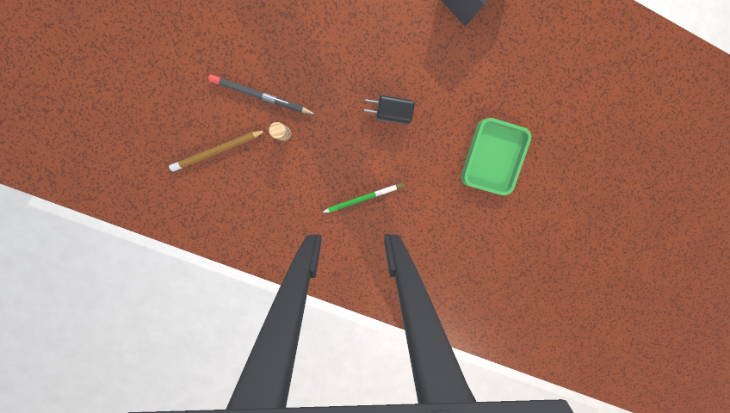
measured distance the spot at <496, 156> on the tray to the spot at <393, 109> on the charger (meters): 0.16
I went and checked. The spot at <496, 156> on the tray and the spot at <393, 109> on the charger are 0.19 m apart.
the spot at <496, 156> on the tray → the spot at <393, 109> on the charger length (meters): 0.19
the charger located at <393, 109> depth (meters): 0.41
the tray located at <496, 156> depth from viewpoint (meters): 0.45
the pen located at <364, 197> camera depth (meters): 0.45
